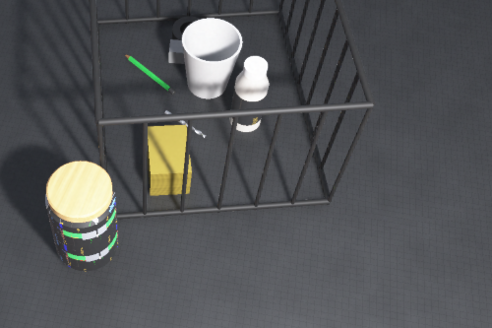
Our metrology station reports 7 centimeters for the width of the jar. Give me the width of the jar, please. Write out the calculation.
Real size = 7.0 cm (from the question)
No estimate is needed, so the answer is 7.0 cm.
